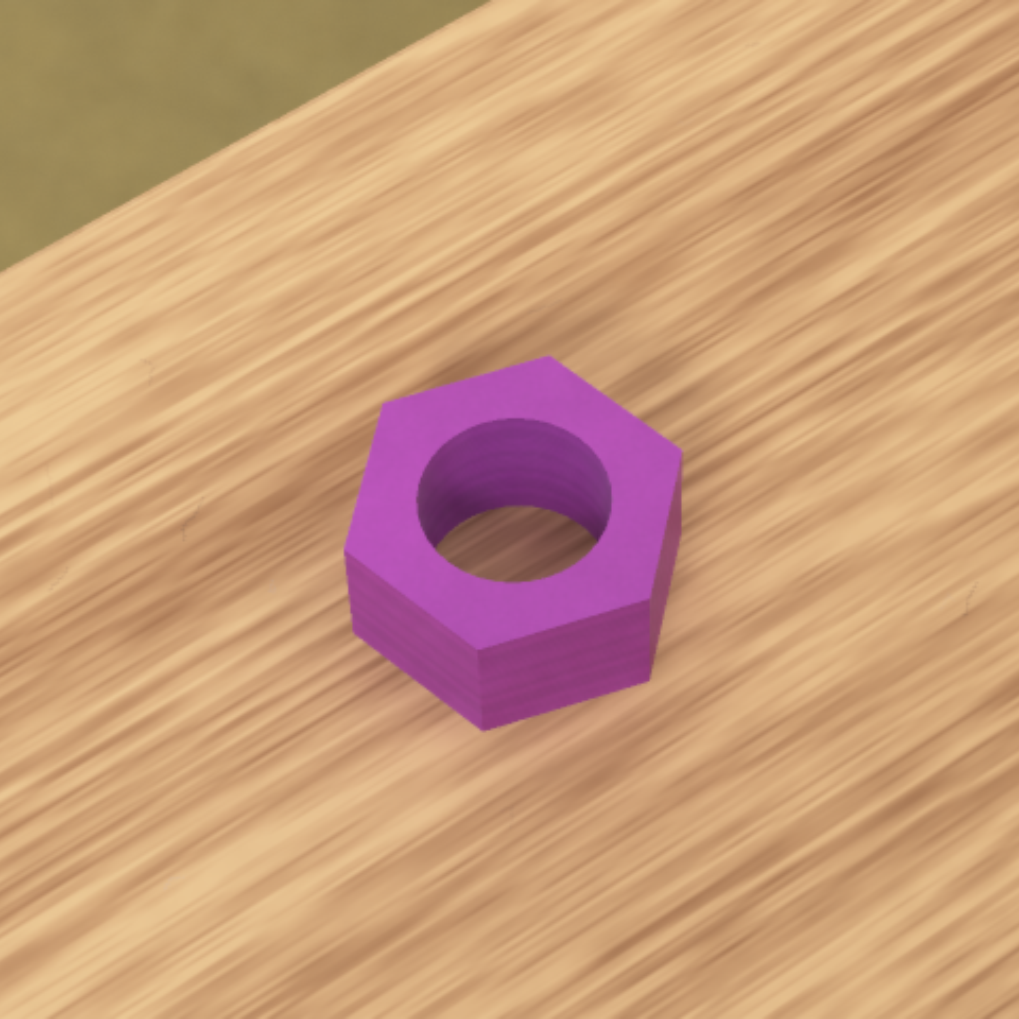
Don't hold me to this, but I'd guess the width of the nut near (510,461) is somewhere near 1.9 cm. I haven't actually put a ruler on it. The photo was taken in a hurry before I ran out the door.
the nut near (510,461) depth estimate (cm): 44.1
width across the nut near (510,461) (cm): 3.4
